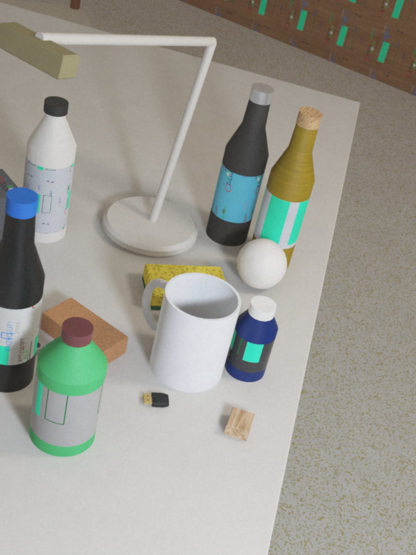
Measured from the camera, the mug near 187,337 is 1001 mm away.
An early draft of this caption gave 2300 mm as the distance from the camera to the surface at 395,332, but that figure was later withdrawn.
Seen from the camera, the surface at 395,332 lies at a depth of 2512 mm.
